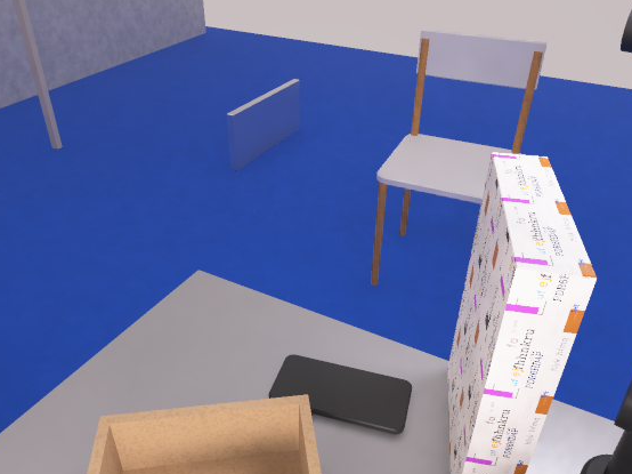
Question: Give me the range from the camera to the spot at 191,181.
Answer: 2.763 m

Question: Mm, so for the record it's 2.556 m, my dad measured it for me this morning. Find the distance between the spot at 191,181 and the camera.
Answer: 2.556 m

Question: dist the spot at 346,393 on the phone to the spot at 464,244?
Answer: 1.65 m

